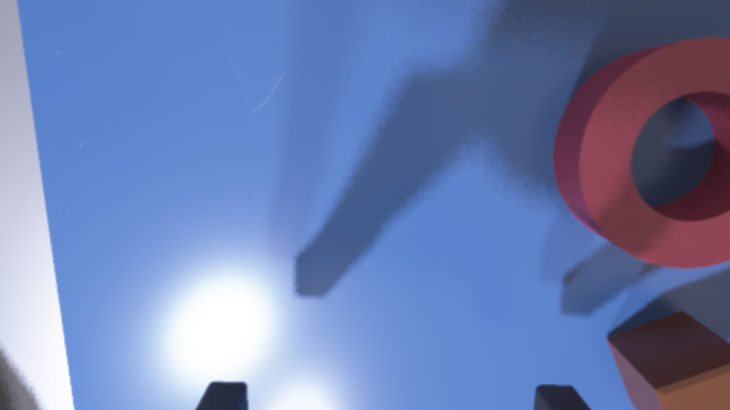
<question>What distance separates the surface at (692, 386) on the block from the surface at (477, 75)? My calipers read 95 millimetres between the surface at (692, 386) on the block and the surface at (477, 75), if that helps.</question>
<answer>95 millimetres</answer>
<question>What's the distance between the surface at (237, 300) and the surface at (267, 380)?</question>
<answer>29 millimetres</answer>
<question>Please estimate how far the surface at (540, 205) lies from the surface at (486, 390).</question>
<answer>61 millimetres</answer>
